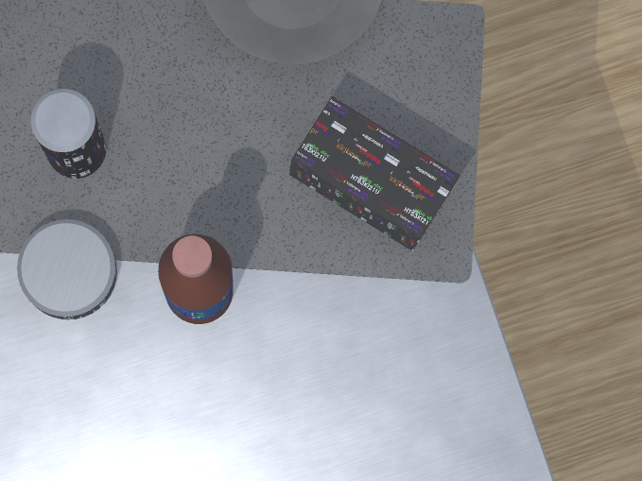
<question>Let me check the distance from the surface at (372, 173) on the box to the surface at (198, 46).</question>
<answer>0.7 feet</answer>
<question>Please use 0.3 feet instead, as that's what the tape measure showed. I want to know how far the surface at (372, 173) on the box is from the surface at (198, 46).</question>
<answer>0.3 feet</answer>
